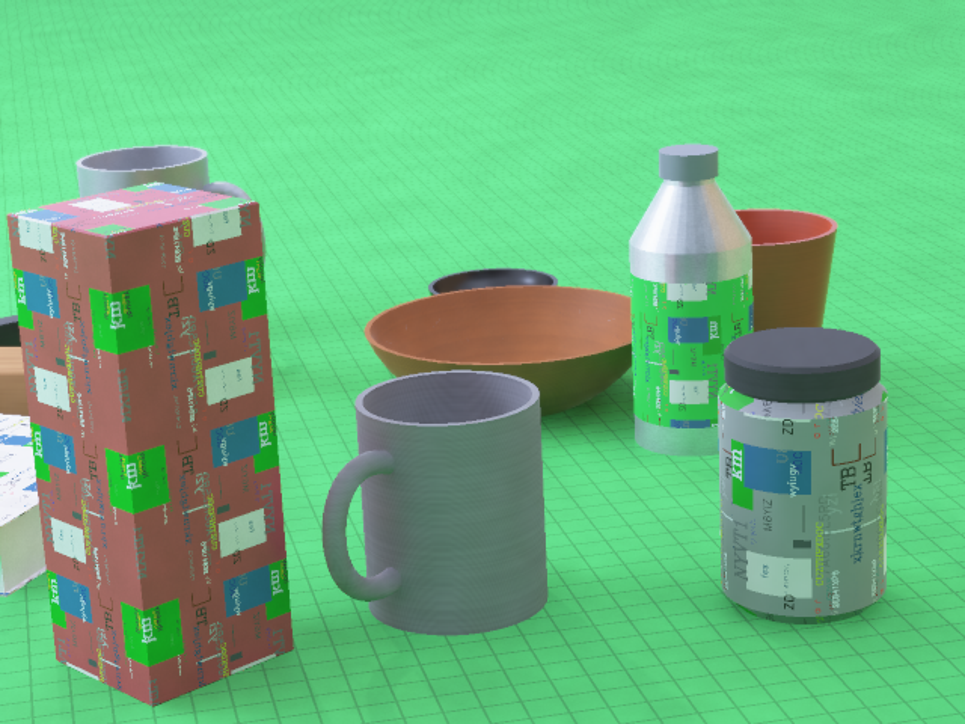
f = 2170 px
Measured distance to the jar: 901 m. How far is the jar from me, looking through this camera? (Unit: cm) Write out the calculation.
901 m can't be right, so I'll go by the picture.
True size ≈ 12.3 cm
Endpoints: (802, 328), (802, 623)
Size in pixels = 623 - 328 = 295 px
Depth = focal length · true size / size in pixels = 2170 · 12.3 / 295 = 90.5 cm
